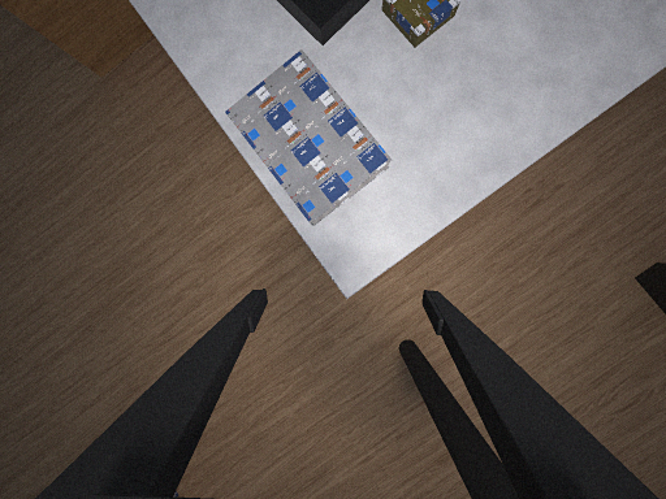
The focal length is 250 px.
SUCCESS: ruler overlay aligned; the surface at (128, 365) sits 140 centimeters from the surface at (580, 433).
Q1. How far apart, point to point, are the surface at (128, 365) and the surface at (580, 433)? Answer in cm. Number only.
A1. 140

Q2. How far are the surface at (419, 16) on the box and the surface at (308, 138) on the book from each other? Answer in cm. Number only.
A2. 19.1

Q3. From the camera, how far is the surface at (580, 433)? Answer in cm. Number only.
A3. 5.6

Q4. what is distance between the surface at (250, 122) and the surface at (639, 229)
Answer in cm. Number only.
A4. 132.8

